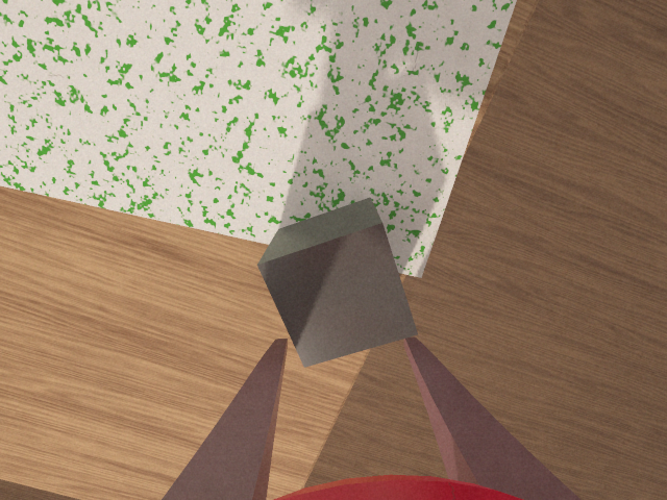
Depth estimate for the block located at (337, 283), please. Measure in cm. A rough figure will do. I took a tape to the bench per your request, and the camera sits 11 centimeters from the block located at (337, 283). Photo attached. 11 centimeters.
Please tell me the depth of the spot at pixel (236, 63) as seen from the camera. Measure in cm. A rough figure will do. 13 centimeters.
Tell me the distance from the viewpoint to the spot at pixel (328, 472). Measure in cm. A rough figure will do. 138 centimeters.
